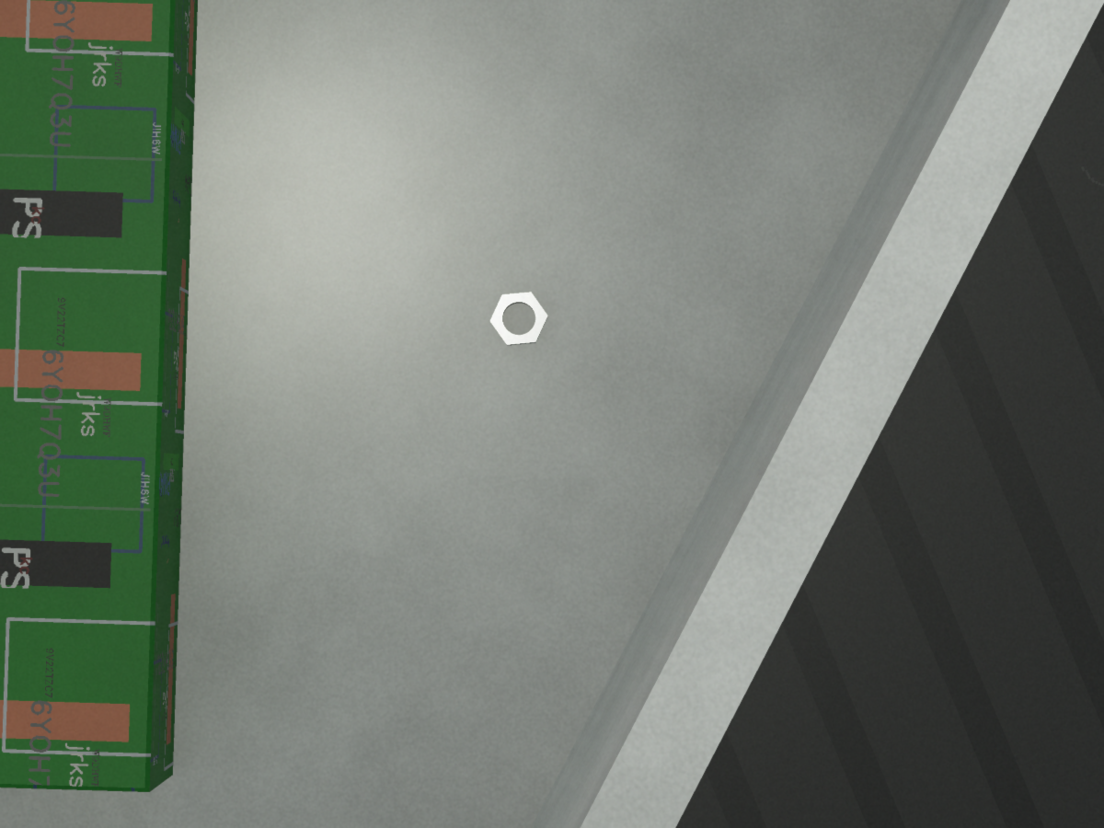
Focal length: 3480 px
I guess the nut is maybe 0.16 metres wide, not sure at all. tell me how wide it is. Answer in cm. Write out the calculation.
Depth ~ 66.9 cm
Edge pixels: (490, 321), (546, 316)
Apparent span = sqrt((546 - 490)**2 + (321 - 316)**2) = 56 px
Physical span = depth * apparent span / focal length = 66.9 * 56 / 3480 = 1.1 cm
